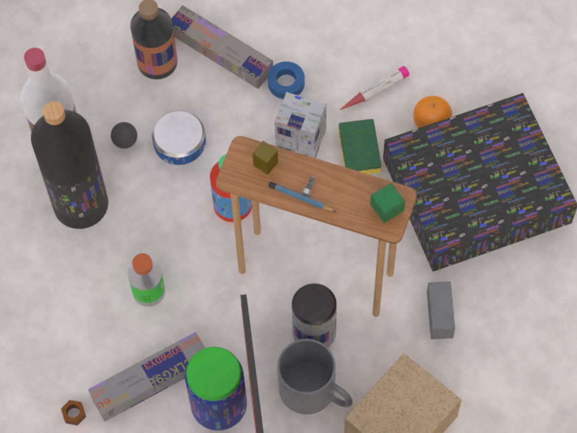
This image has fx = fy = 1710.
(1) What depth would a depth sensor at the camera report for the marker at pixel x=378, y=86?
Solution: 2.8 metres
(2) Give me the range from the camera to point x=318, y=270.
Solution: 2.7 metres
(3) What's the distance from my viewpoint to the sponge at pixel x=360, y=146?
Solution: 2.7 metres
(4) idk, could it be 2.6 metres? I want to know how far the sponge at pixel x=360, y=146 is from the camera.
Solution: 2.7 metres
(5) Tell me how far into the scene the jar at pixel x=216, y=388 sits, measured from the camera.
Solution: 2.4 metres
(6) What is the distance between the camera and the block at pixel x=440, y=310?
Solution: 2.6 metres
